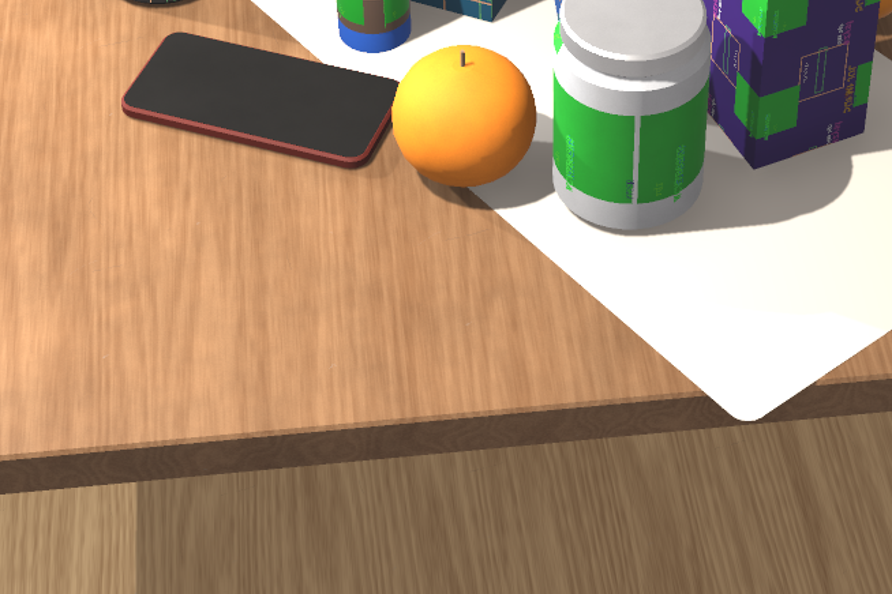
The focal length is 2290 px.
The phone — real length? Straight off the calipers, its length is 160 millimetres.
160 millimetres.
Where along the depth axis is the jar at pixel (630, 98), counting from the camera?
About 1226 millimetres.
